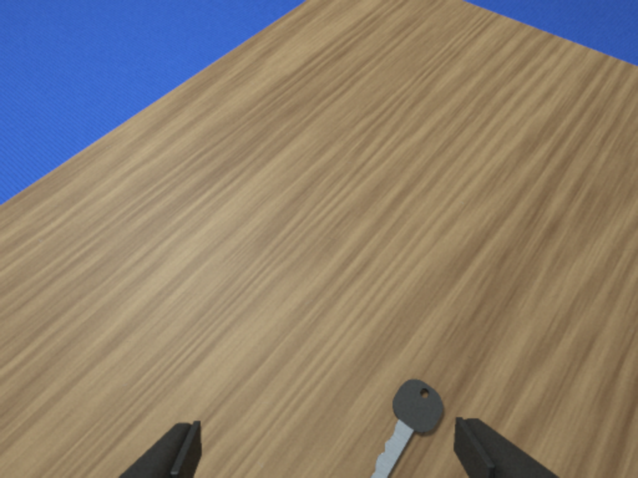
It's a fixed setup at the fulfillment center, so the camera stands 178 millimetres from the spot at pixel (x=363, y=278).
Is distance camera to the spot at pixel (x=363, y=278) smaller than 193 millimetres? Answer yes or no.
Yes.
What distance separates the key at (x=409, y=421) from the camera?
The range from the camera to the key at (x=409, y=421) is 145 millimetres.
